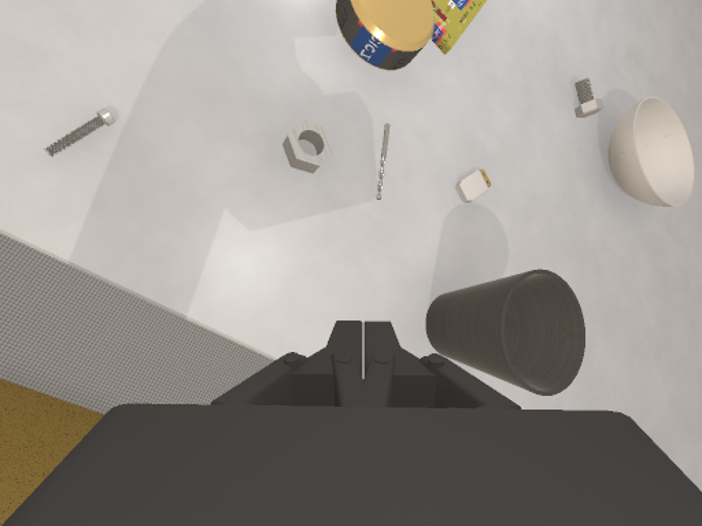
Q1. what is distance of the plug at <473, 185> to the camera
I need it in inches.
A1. Approx. 13.2 inches.

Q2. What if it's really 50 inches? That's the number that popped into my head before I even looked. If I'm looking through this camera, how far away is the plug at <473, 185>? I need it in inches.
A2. Approx. 13.2 inches.

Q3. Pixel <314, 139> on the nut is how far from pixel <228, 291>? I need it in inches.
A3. Approx. 5.3 inches.

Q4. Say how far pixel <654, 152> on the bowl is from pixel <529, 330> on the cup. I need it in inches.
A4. Approx. 15.6 inches.

